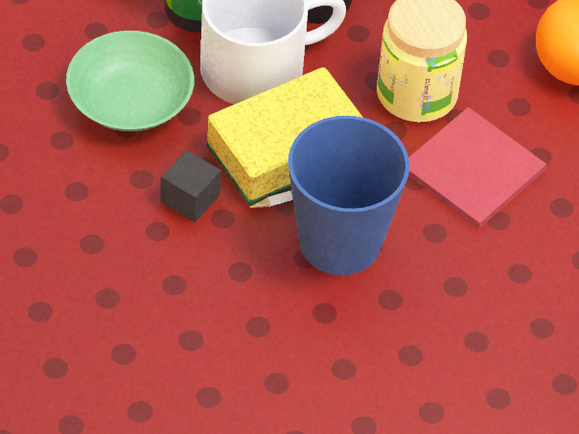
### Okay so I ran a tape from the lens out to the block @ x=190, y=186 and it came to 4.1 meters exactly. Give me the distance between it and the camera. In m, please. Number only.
4.1

